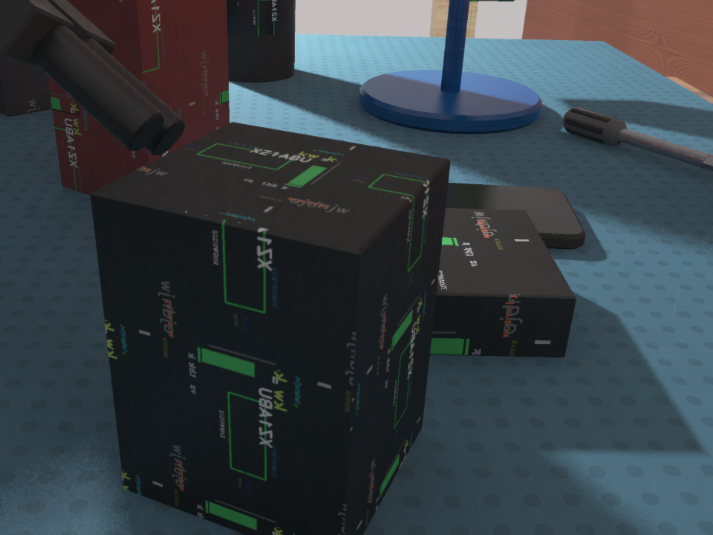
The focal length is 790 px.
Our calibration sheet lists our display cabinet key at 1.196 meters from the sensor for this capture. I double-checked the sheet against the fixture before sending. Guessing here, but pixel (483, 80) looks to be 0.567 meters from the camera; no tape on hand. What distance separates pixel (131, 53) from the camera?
Approximately 0.391 meters
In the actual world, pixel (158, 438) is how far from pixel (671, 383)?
Approximately 0.196 meters
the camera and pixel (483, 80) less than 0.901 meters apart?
Yes
